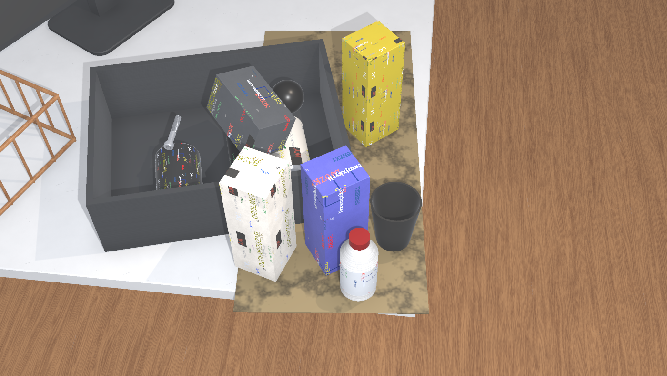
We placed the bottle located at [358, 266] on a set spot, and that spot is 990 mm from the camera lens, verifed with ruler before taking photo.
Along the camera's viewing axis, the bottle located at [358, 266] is 990 mm out.
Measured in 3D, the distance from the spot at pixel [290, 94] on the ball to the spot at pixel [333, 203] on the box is 252 mm.
